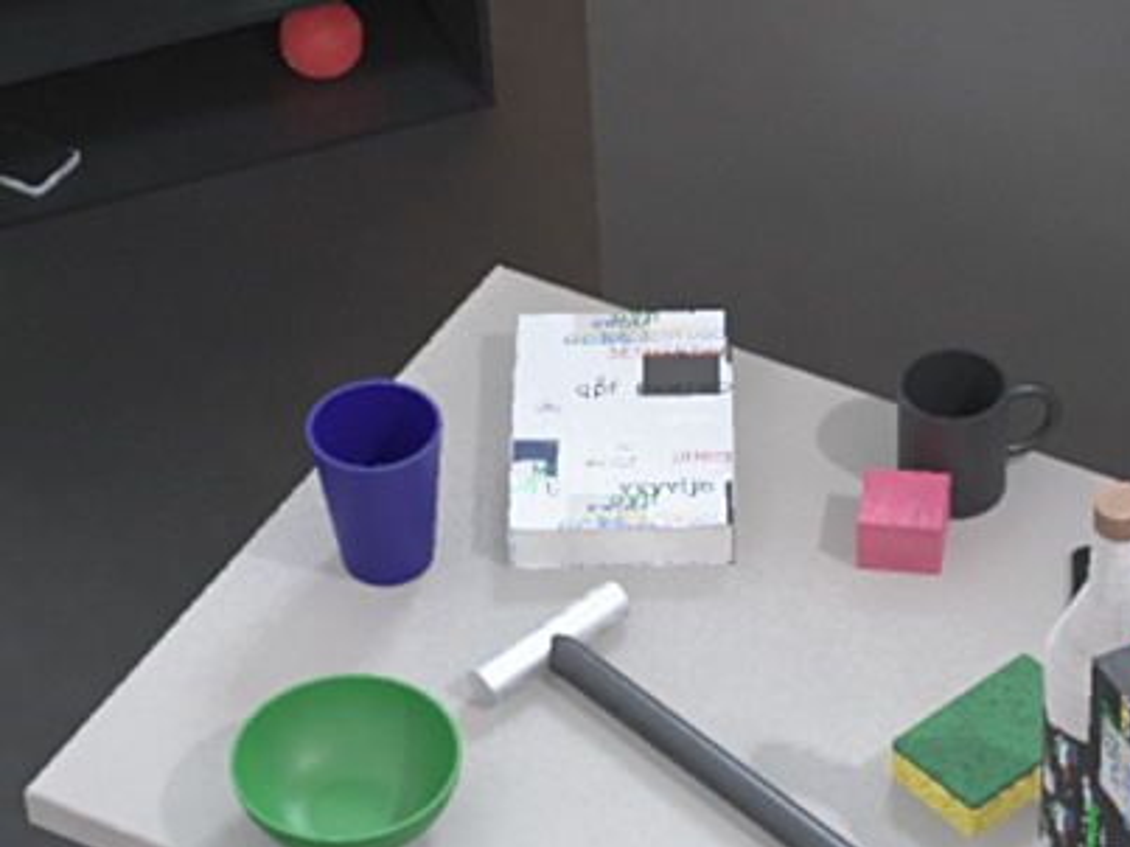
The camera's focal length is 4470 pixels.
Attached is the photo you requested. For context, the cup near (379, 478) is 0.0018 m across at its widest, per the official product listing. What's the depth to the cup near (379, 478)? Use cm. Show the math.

0.0018 m can't be right, so I'll go by the picture.
Actual size ≈ 7.2 cm
Edge pixels: (321, 483), (438, 483)
Apparent size = 438 - 321 = 117 px
Depth = focal length * actual size / apparent size = 4470 * 7.2 / 117 = 275.1 cm
